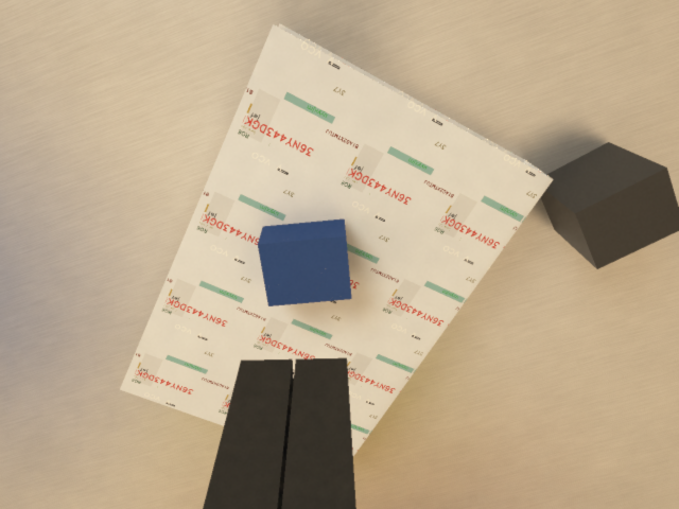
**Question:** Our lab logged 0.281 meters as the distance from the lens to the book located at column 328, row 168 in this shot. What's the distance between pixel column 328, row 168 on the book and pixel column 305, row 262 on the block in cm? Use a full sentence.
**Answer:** Measured point to point, pixel column 328, row 168 on the book and pixel column 305, row 262 on the block are 5.5 cm apart.

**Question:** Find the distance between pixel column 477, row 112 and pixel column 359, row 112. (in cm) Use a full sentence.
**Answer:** The segment joining pixel column 477, row 112 and pixel column 359, row 112 has a length of 8.8 cm.

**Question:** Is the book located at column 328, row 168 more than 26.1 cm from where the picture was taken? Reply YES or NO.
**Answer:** YES.

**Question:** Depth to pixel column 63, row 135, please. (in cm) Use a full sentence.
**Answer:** The z-distance from the camera to pixel column 63, row 135 is 31 cm.

